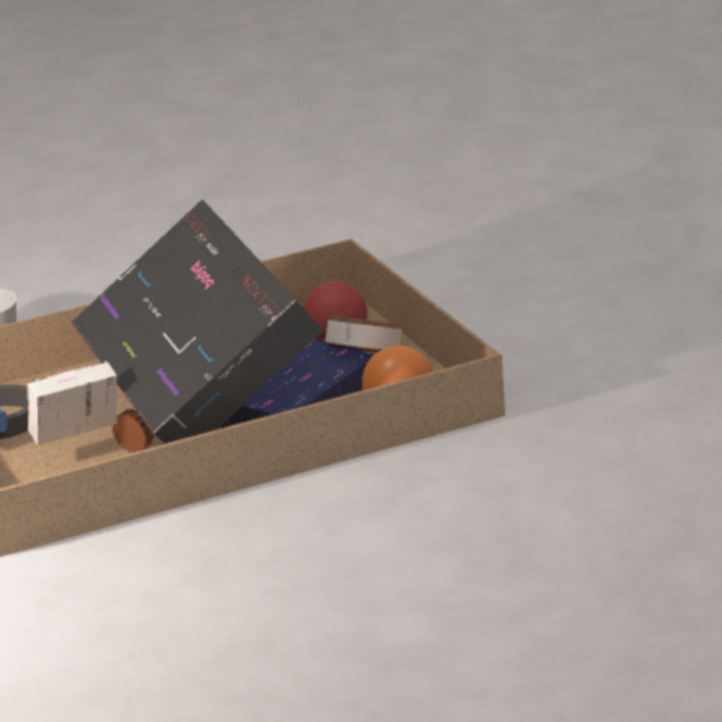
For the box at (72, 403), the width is 10 cm.
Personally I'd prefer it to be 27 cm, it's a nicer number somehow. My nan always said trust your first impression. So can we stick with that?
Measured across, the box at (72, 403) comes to 10 cm.
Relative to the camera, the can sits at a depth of 271 cm.
